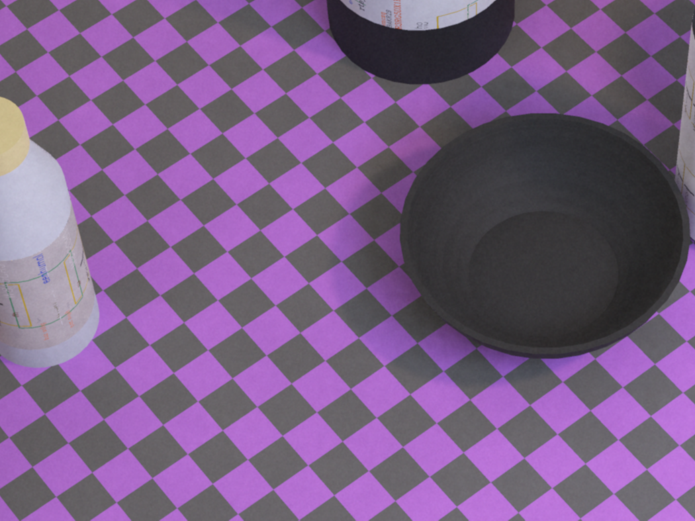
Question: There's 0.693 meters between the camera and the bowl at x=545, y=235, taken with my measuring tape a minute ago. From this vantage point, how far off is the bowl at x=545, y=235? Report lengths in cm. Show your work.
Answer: Distance = 69.3 cm (from the question)
There's nothing to calculate: the depth is 69.3 cm.
